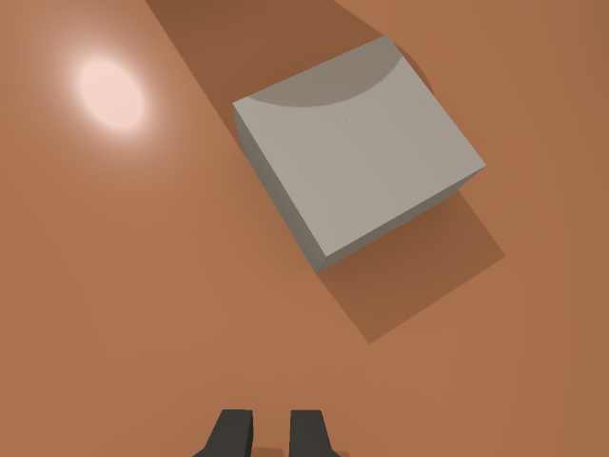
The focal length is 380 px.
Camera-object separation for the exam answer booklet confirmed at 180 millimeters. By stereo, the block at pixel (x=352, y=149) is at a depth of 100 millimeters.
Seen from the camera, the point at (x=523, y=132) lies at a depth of 135 millimeters.
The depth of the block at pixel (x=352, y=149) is 100 millimeters.
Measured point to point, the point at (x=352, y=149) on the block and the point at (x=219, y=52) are 69 millimeters apart.
